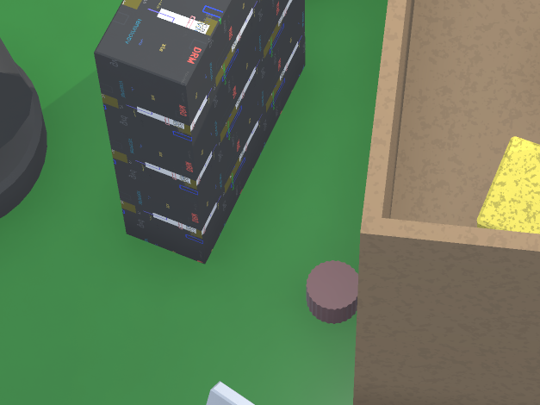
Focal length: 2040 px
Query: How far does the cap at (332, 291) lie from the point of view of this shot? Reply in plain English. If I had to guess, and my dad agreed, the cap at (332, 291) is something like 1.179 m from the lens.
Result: Around 1.21 m.
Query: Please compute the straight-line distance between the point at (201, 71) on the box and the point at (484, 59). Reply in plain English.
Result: That's roughly 0.285 m.
